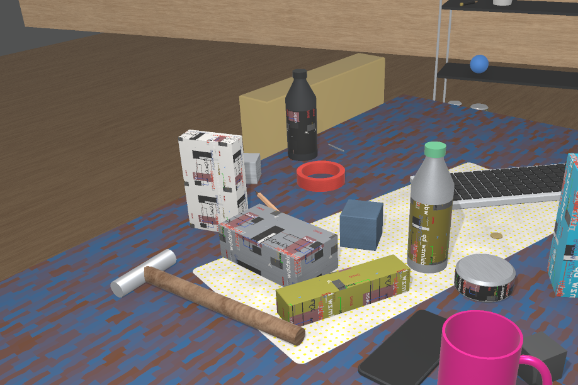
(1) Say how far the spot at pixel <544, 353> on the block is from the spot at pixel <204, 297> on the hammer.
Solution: ~45.7 centimetres
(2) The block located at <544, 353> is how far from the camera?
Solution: ~76.4 centimetres
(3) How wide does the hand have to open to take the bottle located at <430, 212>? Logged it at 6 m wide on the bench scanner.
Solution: 6 m can't be right. It looks like about 6 centimetres.
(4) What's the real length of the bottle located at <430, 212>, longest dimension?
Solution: ~20.2 centimetres
